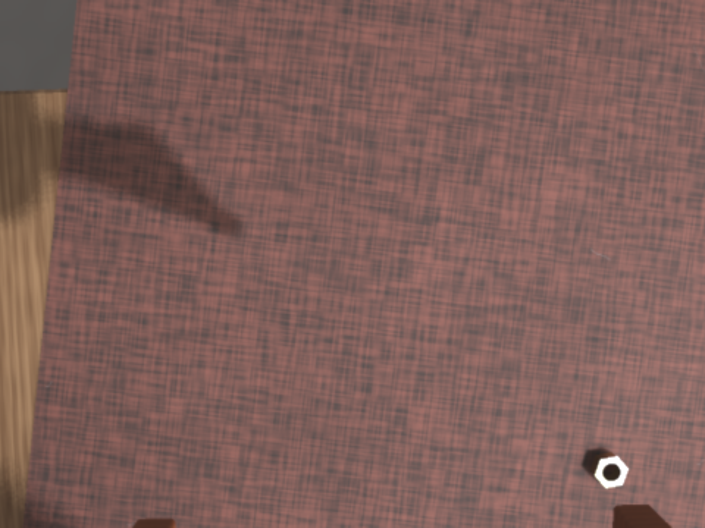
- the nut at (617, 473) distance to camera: 11.5 in
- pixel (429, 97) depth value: 11.4 in
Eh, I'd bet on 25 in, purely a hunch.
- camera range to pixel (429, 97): 11.4 in
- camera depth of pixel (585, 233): 11.5 in
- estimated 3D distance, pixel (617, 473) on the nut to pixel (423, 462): 3.4 in
